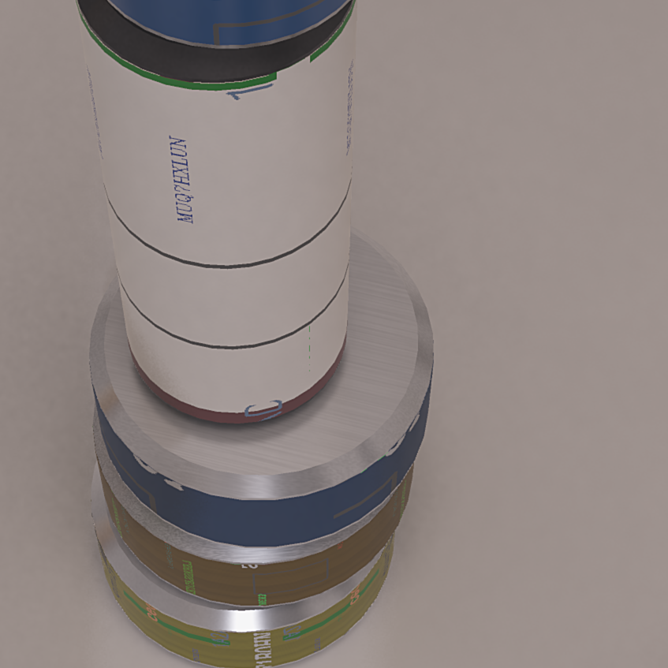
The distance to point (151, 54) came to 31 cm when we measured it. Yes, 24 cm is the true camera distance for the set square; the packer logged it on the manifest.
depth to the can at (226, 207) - 34 cm.
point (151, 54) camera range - 31 cm.
